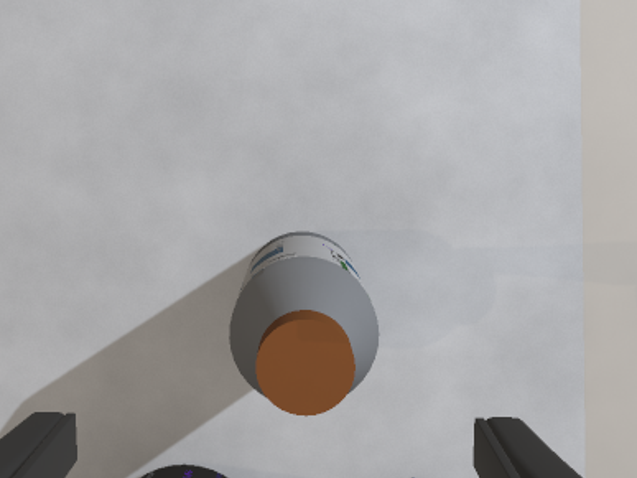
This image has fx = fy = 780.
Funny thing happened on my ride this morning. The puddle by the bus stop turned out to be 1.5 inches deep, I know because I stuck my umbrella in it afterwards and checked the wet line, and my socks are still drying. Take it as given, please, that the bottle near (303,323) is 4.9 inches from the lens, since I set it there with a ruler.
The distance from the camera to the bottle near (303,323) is 4.9 inches.
